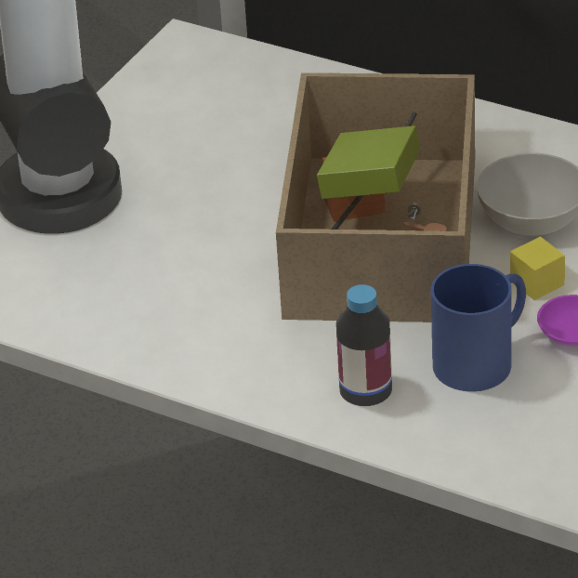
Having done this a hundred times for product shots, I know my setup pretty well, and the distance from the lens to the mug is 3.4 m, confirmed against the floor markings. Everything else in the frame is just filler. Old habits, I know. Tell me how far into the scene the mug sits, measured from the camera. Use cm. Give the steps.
Distance from the camera = 340.0 cm (your figure)
No estimate is needed, so the answer is 340.0 cm.
